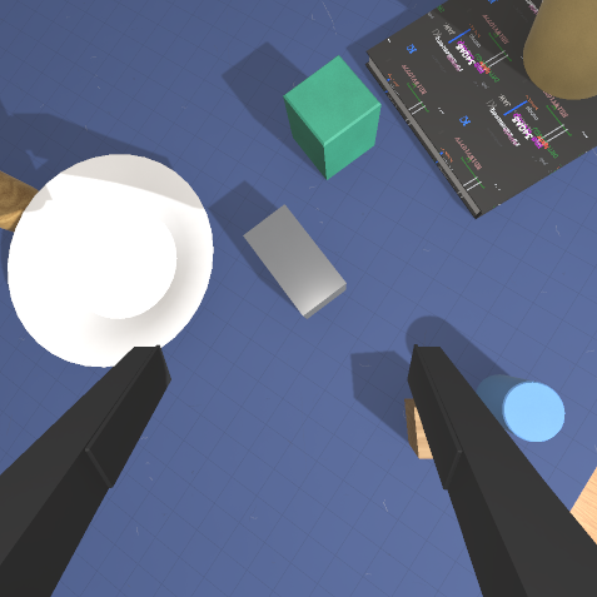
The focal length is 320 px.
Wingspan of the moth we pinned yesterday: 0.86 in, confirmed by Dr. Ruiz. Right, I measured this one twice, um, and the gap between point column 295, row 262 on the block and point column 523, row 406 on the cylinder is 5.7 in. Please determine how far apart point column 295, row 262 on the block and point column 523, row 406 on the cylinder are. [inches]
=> 5.7 in
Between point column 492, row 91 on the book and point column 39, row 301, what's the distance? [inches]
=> Approx. 13.1 in
